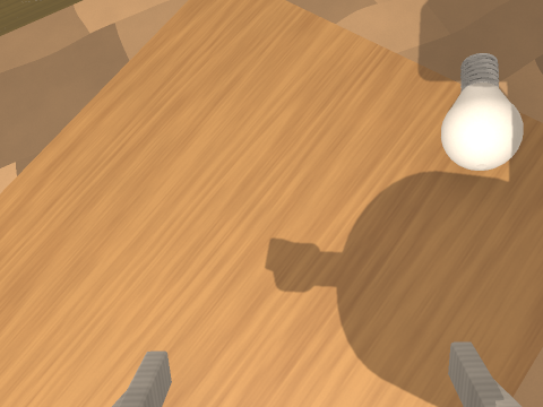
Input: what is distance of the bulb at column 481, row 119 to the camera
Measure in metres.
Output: Approximately 0.176 m
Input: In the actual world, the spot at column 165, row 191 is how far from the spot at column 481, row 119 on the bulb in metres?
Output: Approximately 0.157 m
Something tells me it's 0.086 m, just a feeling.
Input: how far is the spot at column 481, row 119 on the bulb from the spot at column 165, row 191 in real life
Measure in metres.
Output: Approximately 0.157 m
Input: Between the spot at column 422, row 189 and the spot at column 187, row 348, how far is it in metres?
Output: Approximately 0.132 m
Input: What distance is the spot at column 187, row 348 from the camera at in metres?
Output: Approximately 0.204 m
